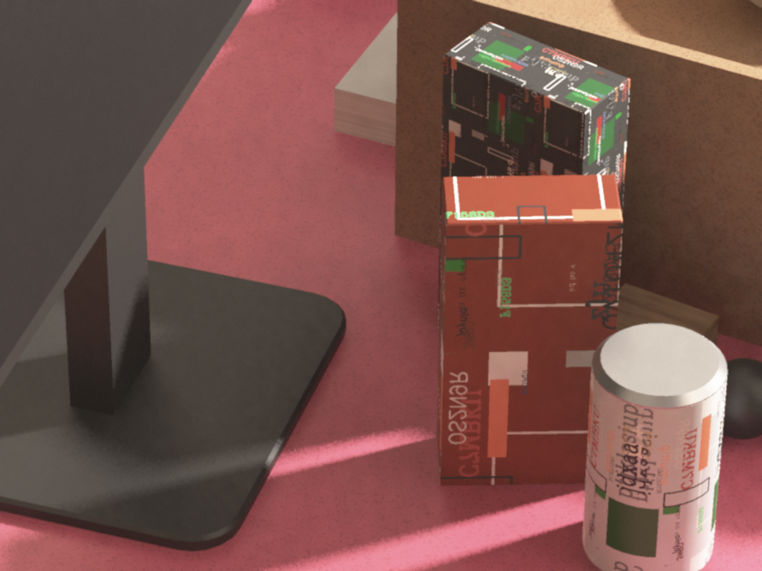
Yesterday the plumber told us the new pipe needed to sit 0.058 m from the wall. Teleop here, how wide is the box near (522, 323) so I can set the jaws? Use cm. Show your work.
Depth ≈ 186.9 cm
Opposite edges: (438, 328), (615, 331)
Size in pixels = √((615 - 438)² + (331 - 328)²) = 177 px
Focal length ≈ 3720 px
True size = depth · size in pixels / focal length = 186.9 · 177 / 3720 = 8.9 cm
